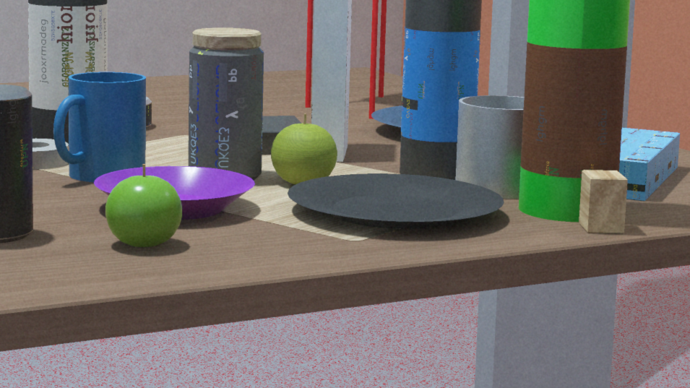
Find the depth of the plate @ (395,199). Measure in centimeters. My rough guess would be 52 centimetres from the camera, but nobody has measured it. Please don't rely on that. I'd say 129 centimetres.
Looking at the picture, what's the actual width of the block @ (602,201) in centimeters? Approximately 4 centimetres.
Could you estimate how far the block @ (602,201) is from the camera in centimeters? It's about 119 centimetres away.
